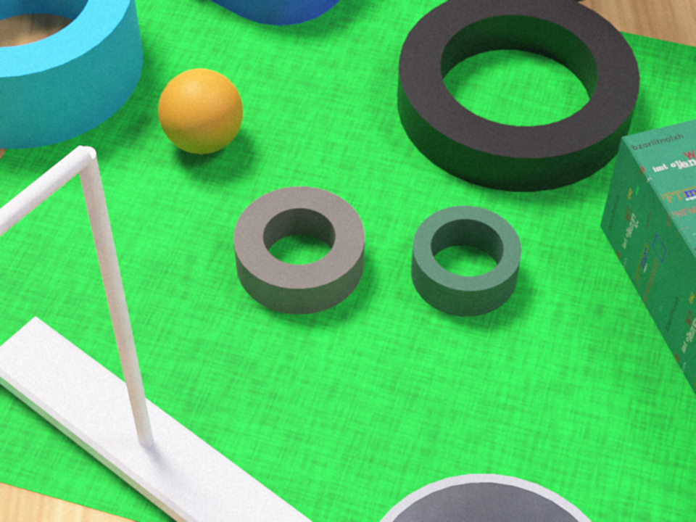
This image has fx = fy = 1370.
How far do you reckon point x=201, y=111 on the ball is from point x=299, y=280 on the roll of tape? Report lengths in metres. 0.098m
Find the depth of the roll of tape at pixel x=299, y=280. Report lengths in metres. 0.587m
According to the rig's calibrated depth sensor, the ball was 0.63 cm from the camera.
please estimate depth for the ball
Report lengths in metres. I think there's been a mix-up: it looks like 0.626m, not 0.63 cm.
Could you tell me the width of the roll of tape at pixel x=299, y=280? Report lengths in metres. 0.057m
